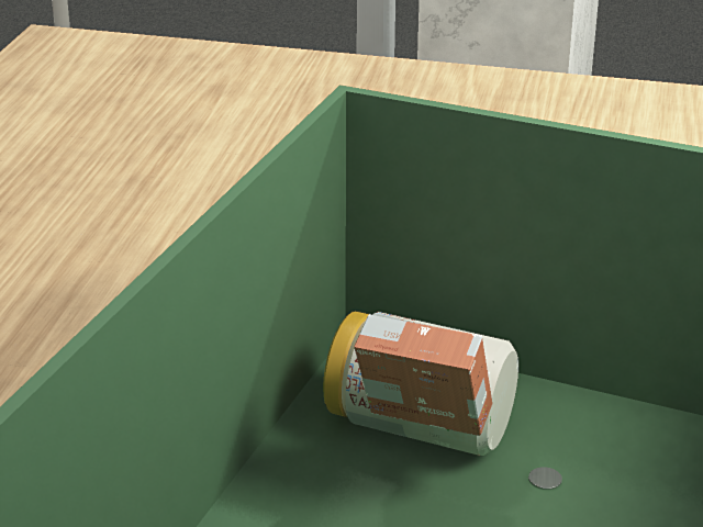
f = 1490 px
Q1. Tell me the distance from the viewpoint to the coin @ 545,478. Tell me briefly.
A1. Roughly 1061 mm.

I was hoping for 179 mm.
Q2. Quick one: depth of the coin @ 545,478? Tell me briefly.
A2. The depth is 1061 mm.

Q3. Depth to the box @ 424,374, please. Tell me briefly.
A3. 982 mm.

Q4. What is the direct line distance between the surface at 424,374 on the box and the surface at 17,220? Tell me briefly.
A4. Estimated: 564 mm.

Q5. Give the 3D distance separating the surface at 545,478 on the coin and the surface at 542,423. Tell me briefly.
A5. Roughly 69 mm.

